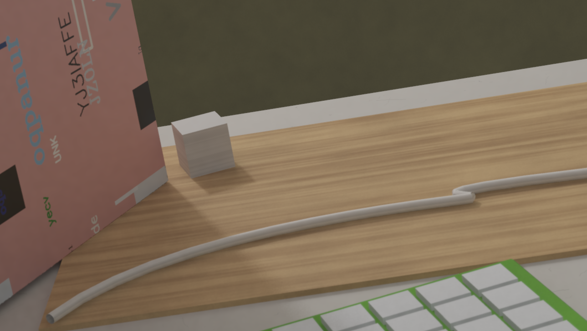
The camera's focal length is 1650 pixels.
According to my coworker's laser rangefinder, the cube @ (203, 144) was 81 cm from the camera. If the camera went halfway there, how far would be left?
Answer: It works out to 40.5 cm.
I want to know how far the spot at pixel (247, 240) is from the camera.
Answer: 72.4 cm.
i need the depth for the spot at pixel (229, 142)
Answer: The camera is 81.4 cm from the spot at pixel (229, 142).
